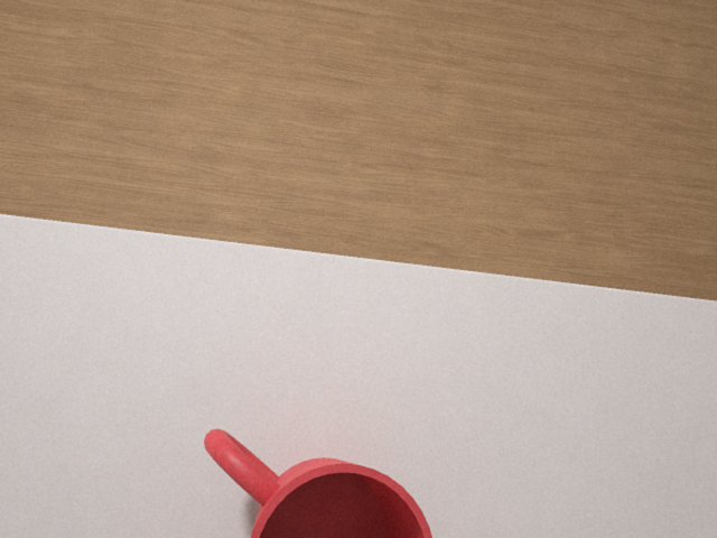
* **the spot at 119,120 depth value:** 109.6 centimeters
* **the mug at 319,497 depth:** 28.5 centimeters
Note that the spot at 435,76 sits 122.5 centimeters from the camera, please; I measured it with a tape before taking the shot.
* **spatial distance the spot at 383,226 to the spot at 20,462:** 87.5 centimeters
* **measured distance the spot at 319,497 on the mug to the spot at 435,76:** 109.5 centimeters
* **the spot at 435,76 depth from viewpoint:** 122.5 centimeters
